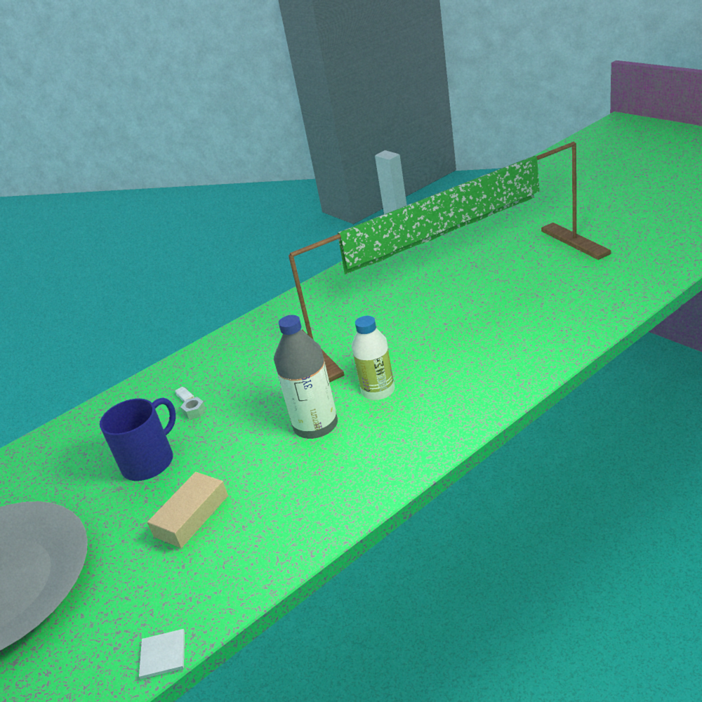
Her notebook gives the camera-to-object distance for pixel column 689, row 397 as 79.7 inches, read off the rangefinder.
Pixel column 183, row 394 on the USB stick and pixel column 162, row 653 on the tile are 19.4 inches apart.
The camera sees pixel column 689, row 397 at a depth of 79.7 inches.
